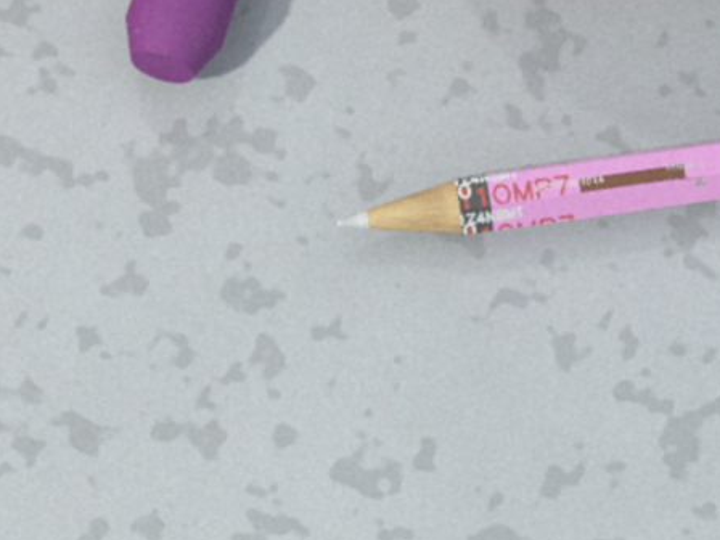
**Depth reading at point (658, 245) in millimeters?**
1203 millimeters

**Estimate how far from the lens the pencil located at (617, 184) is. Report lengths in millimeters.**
1197 millimeters

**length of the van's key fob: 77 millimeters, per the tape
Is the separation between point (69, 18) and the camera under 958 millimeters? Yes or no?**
no

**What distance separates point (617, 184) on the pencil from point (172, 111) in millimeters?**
78 millimeters

